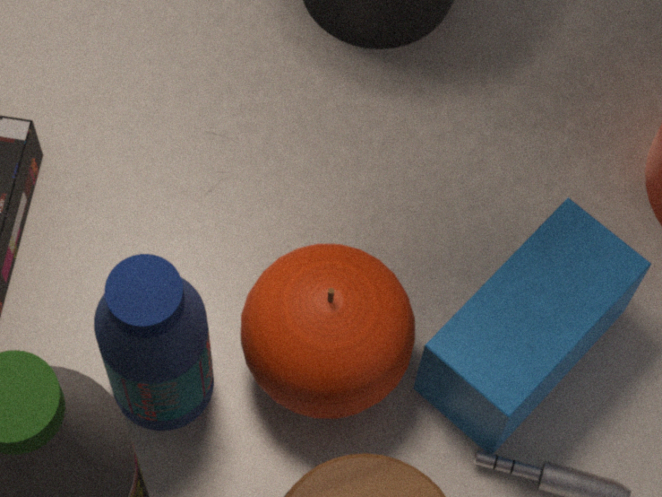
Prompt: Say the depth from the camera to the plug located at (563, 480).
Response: About 24.9 inches.

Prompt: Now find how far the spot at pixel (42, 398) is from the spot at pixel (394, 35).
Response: About 13 inches.

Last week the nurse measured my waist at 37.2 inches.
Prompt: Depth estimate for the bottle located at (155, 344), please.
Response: About 22.4 inches.

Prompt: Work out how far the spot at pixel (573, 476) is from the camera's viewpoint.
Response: About 24.9 inches.

